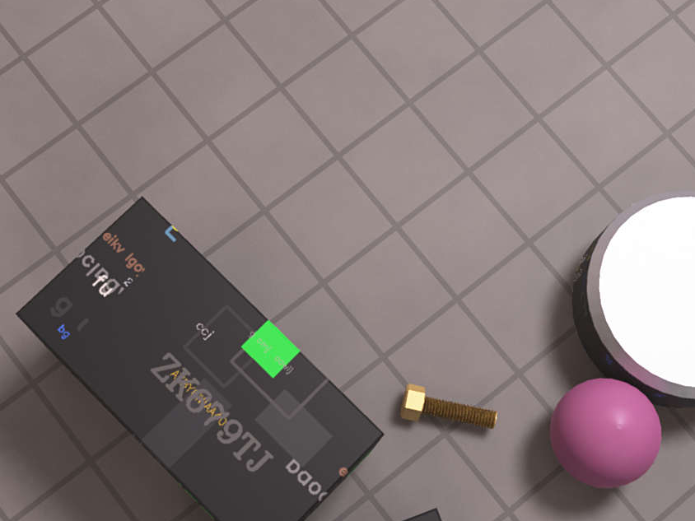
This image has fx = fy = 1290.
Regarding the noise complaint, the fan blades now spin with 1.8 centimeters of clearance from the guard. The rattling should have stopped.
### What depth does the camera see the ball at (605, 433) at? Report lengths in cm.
~49.1 centimeters

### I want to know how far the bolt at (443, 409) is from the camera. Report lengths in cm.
~52.3 centimeters

